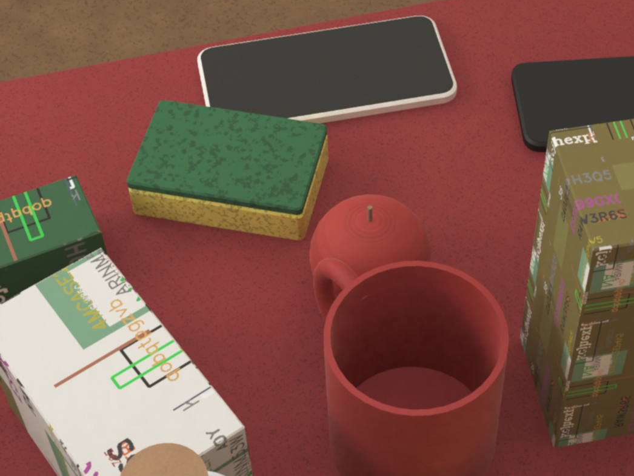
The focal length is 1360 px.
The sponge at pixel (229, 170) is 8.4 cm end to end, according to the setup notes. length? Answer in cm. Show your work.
Real size: about 8.4 cm, as given
No estimate is needed, so the answer is 8.4 cm.
